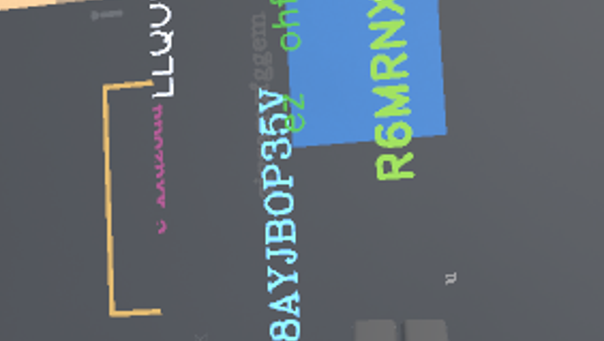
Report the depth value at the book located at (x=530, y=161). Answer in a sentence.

The distance between the lens and the book located at (x=530, y=161) is 0.139 m.

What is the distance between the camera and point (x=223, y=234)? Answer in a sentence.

Seen from the camera, point (x=223, y=234) lies at a depth of 0.152 m.

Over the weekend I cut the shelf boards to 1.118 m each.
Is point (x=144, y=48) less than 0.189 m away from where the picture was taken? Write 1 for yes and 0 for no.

1

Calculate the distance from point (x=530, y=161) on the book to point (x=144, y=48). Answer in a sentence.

The 3D distance between point (x=530, y=161) on the book and point (x=144, y=48) comes to 0.084 m.

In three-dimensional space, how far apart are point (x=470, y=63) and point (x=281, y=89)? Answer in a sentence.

The distance from point (x=470, y=63) to point (x=281, y=89) is 0.039 m.

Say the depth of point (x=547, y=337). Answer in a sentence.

The distance from the camera to point (x=547, y=337) is 0.134 m.

